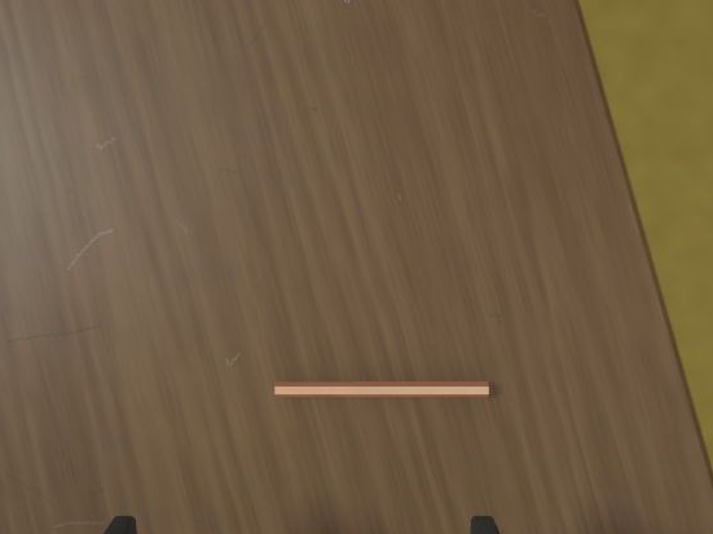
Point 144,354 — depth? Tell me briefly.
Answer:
Approximately 17.8 centimetres.
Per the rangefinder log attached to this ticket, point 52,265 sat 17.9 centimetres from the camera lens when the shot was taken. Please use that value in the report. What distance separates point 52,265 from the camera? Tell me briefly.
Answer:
Depth: 17.9 centimetres.
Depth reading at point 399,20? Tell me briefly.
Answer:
17.5 centimetres.
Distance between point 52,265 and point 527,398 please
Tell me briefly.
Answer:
Straight line: 12.8 centimetres.
